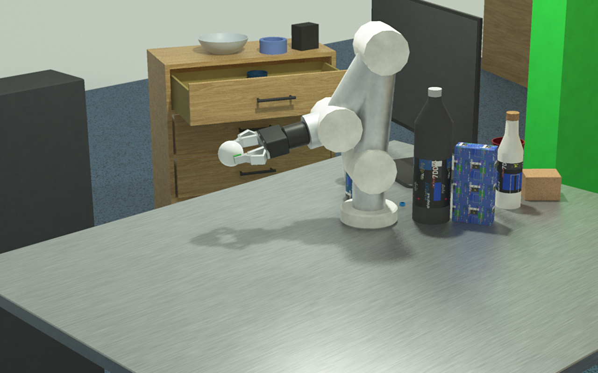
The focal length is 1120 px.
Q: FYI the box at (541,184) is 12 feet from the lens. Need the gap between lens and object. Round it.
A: 12 feet
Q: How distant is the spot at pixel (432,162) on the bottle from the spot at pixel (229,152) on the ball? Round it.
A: 2 feet
